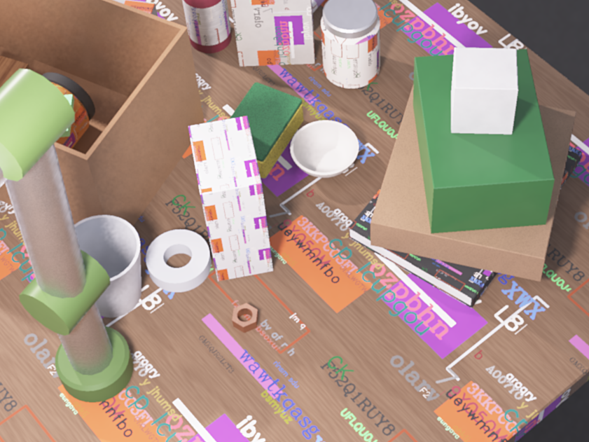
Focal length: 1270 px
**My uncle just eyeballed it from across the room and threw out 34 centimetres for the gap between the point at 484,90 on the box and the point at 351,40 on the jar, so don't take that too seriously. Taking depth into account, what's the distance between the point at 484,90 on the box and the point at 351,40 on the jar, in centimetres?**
~27 cm

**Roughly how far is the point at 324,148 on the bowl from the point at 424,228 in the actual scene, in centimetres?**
approx 20 cm

